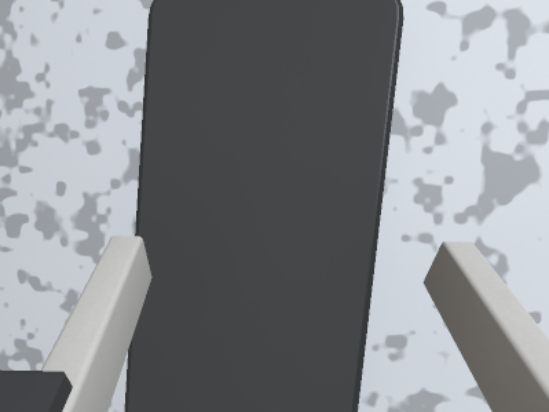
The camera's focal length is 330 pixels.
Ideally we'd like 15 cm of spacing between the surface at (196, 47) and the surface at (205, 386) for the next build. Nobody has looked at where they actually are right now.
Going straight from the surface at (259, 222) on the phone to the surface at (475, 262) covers 5.1 cm.
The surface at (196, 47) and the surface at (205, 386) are 9.7 cm apart.
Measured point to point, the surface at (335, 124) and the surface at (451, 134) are 3.3 cm apart.
